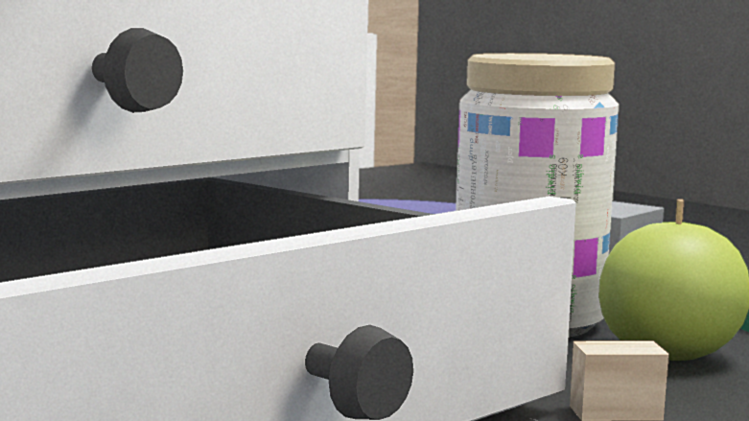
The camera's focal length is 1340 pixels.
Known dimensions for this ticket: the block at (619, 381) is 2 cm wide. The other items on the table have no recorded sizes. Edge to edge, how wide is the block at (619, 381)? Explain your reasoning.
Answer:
Physical size ~ 2.0 cm (given)
There's nothing to calculate: the width is 2.0 cm.
